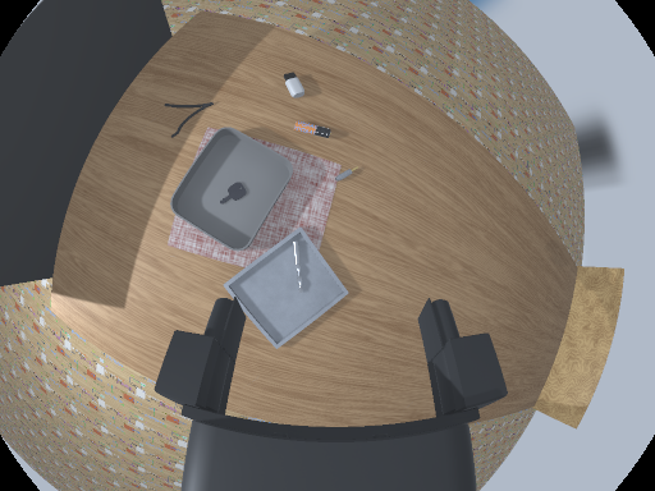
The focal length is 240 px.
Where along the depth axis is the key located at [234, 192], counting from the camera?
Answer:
14.1 inches
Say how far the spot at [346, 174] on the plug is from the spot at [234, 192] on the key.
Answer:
7.6 inches
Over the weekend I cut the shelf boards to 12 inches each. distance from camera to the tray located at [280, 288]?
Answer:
15 inches
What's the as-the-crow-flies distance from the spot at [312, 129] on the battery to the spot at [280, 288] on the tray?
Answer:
11 inches
